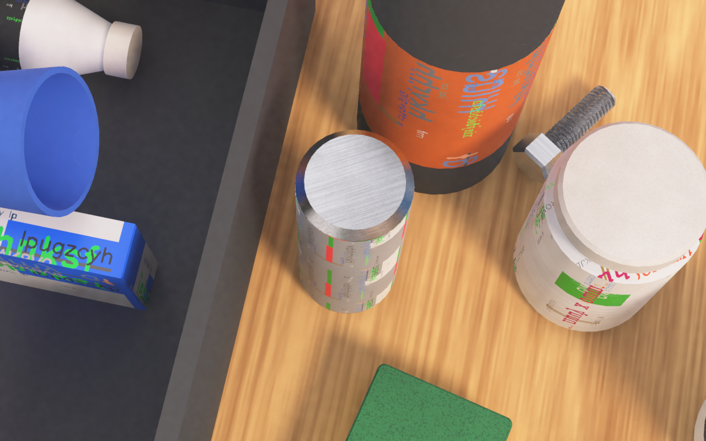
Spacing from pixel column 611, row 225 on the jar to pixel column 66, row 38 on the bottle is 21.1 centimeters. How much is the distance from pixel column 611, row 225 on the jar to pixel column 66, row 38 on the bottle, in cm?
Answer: 21.1 centimeters
